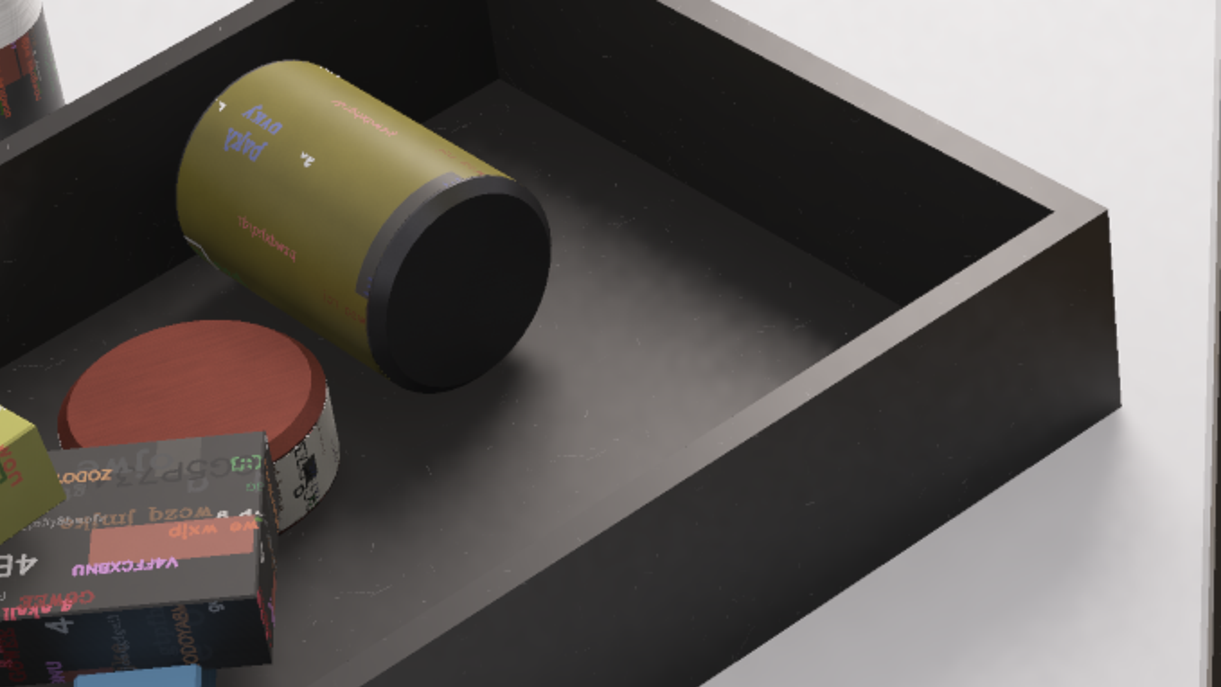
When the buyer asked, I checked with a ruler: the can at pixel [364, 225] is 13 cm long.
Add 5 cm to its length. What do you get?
18 cm
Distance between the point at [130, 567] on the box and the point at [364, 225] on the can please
16 cm
